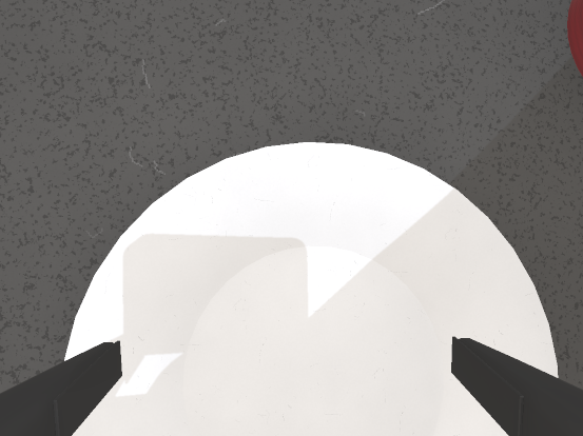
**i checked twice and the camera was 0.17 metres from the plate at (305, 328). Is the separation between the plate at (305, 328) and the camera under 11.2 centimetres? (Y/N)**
N

